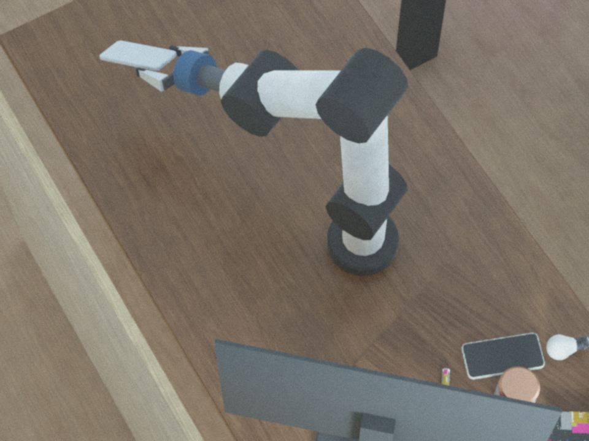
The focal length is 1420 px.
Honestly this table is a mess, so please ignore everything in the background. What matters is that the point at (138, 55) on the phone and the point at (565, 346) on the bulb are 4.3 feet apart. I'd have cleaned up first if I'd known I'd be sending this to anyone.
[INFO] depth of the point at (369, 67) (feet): 10.1
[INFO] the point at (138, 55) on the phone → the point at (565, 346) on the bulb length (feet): 4.3
